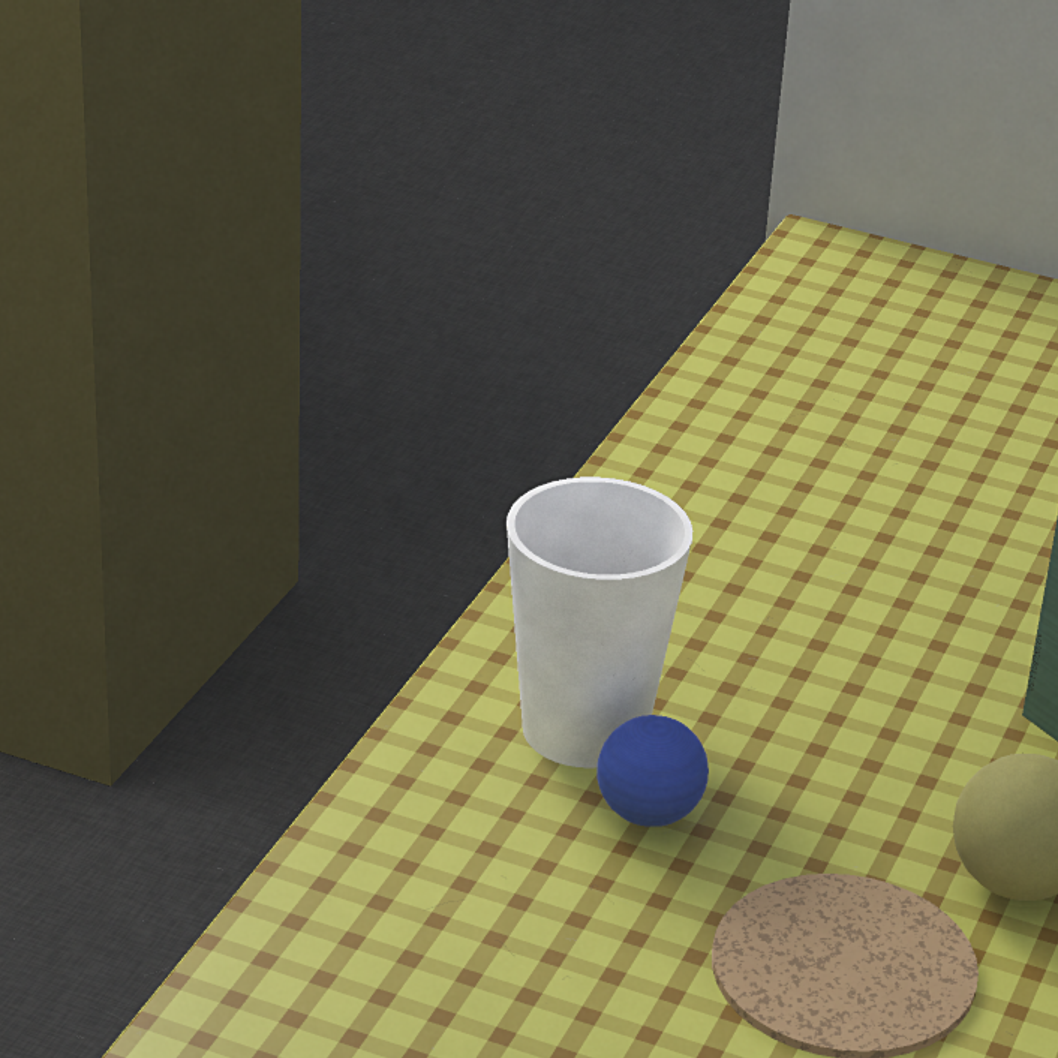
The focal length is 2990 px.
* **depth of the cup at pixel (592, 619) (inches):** 44.4
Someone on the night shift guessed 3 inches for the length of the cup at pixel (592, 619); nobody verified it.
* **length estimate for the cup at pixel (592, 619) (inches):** 4.2
